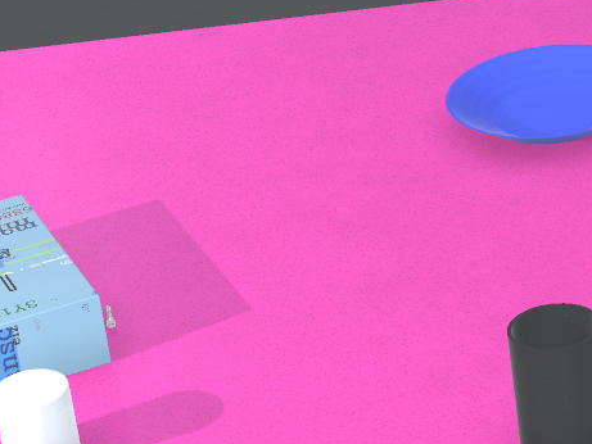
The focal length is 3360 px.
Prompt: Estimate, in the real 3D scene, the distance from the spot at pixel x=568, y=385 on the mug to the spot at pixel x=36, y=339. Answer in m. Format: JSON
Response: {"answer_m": 0.46}

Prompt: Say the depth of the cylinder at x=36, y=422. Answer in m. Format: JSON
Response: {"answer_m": 2.49}

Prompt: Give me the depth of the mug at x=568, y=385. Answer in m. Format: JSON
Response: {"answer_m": 2.39}

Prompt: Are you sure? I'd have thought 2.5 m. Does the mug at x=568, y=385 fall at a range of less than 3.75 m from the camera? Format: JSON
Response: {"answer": true}

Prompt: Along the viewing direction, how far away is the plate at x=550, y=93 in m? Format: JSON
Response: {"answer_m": 2.96}

